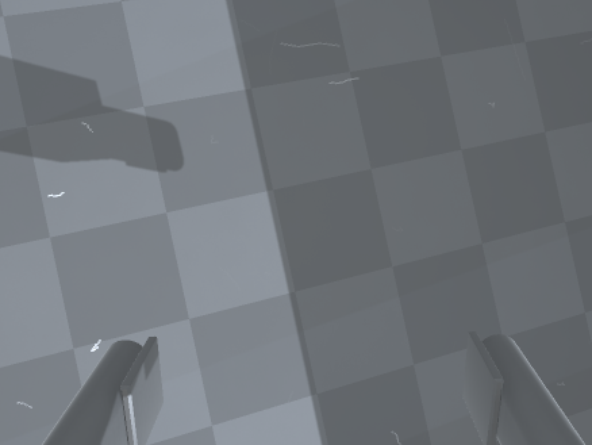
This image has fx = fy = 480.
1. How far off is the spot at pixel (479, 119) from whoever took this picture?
22.4 centimetres.
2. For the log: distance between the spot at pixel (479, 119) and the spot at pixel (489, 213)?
4.6 centimetres.
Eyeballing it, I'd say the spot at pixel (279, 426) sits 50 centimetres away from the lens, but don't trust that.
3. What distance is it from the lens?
21.8 centimetres.
